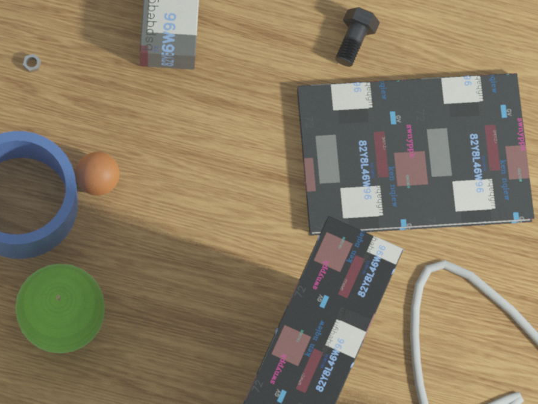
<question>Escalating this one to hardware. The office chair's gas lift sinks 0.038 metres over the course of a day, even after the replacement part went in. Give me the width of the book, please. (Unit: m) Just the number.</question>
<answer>0.12</answer>
